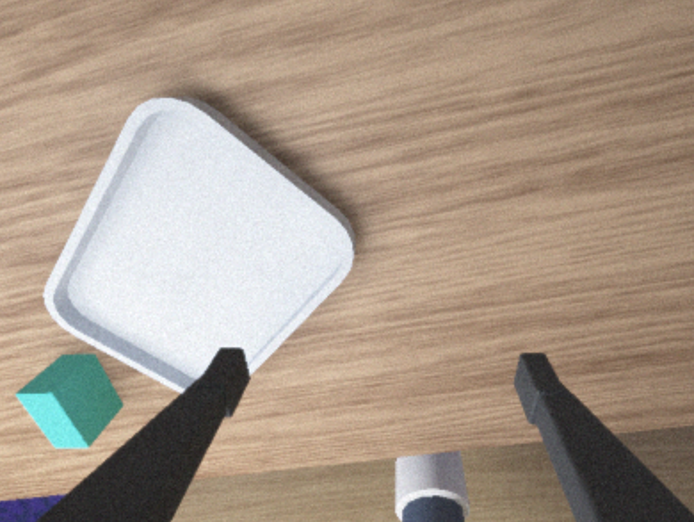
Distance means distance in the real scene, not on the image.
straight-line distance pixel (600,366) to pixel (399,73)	12.4 in
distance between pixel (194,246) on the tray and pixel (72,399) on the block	7.7 in
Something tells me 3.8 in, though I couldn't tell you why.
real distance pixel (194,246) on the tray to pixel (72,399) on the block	7.7 in
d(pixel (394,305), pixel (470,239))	3.5 in
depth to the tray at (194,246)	12.3 in
